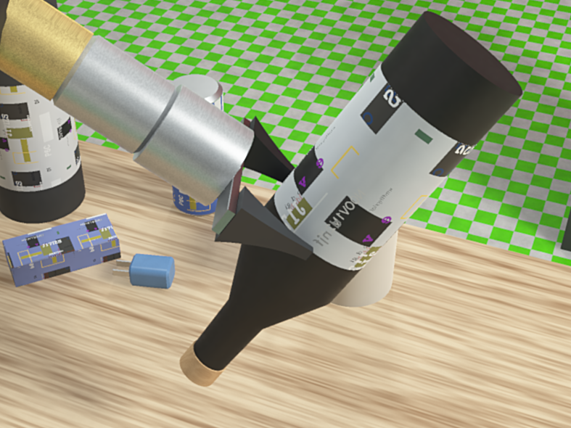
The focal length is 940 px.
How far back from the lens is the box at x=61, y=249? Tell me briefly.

Maybe 850 millimetres.

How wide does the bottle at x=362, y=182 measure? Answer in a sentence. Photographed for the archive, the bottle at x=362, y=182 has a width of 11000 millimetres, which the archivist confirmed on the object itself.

About 73 millimetres, going by the photo. Is 11000 millimetres a typo?

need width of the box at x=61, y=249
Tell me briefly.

Looks like 45 millimetres.

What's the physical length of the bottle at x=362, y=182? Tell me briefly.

Approximately 305 millimetres.

